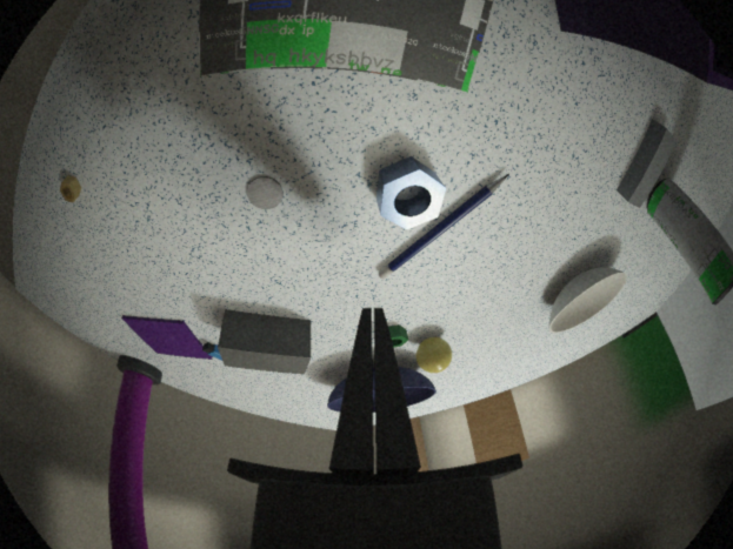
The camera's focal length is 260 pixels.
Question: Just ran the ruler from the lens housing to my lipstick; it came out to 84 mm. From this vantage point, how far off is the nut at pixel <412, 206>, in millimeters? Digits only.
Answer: 141

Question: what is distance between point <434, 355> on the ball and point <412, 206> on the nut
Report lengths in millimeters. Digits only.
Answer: 181

